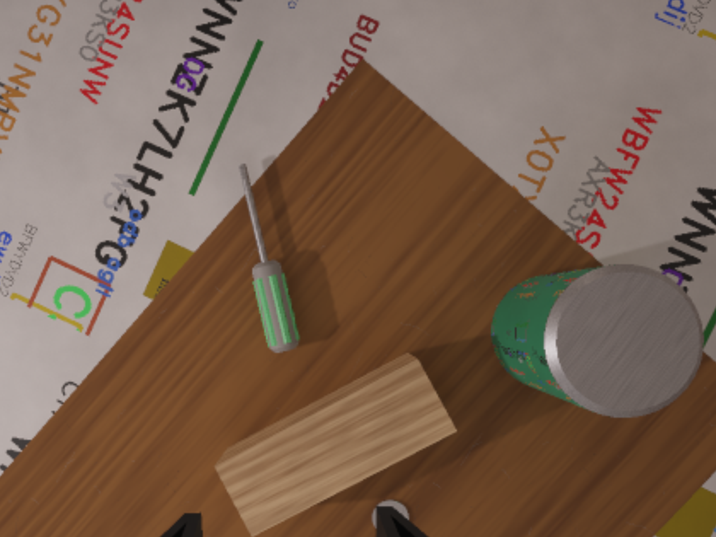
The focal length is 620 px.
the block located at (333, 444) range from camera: 14.2 in.
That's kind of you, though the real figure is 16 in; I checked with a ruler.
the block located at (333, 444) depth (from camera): 16 in.
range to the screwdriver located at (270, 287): 17.5 in.
